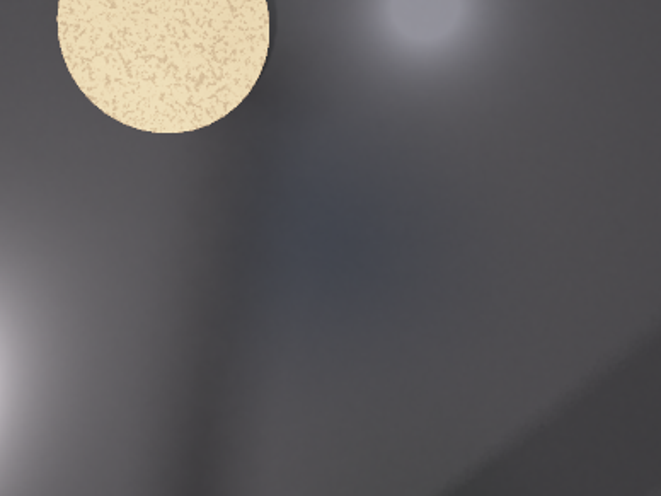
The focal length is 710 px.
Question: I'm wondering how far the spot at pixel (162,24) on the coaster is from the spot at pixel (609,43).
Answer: 8.3 in

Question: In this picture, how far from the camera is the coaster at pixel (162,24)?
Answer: 12.3 in

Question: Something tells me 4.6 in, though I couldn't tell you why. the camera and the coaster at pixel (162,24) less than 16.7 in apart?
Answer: yes

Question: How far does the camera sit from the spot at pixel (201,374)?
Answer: 15.2 in

